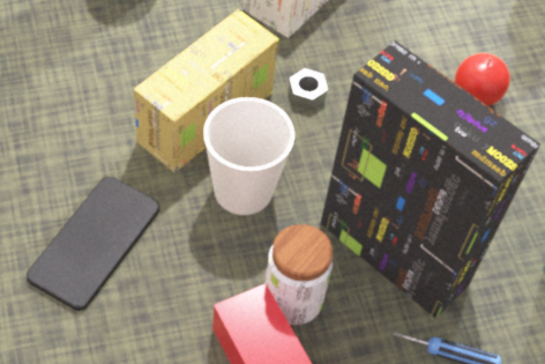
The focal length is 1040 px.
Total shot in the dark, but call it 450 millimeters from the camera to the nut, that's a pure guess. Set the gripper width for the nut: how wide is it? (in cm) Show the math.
Distance from the camera ≈ 118.1 cm
Endpoints: (288, 84), (325, 94)
Size in pixels = √((325 − 288)² + (94 − 84)²) = 38 px
True size = distance from the camera × size in pixels / focal length = 118.1 × 38 / 1040 = 4.3 cm
